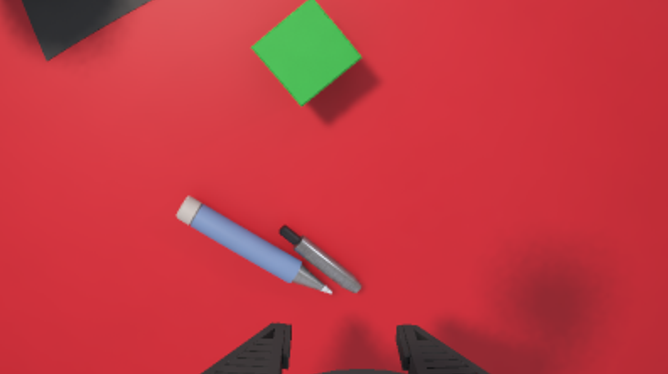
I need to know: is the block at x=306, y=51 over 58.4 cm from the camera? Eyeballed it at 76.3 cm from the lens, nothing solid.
no
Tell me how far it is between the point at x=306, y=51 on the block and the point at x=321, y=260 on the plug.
Estimated: 10.3 cm.
